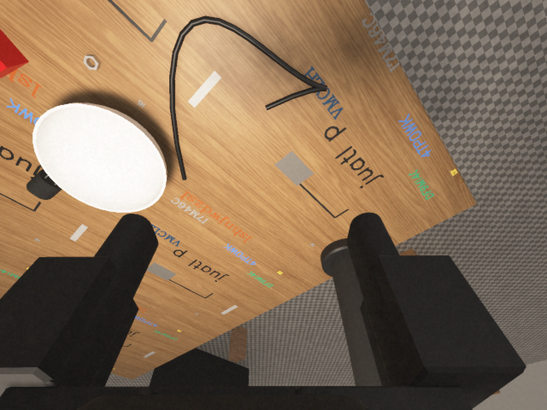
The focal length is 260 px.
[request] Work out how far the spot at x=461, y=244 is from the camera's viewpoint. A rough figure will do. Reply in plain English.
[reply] Maybe 69 inches.
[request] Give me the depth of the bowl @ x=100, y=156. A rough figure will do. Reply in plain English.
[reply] 13 inches, roughly.
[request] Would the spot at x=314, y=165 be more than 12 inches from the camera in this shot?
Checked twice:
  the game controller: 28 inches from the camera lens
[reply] yep
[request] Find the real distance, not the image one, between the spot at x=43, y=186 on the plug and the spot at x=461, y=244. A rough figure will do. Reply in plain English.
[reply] Roughly 83 inches.
